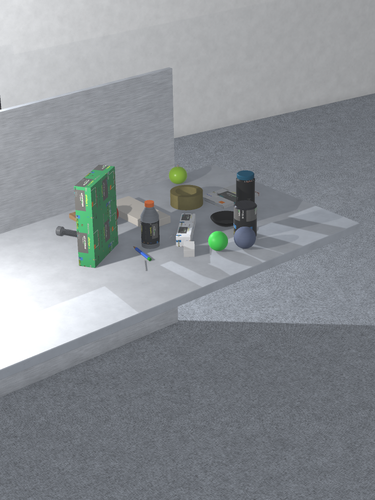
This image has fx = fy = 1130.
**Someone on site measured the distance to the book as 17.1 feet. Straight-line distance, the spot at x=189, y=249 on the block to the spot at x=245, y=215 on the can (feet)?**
1 foot

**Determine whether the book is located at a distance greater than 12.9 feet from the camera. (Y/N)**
Y

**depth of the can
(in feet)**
15.6 feet

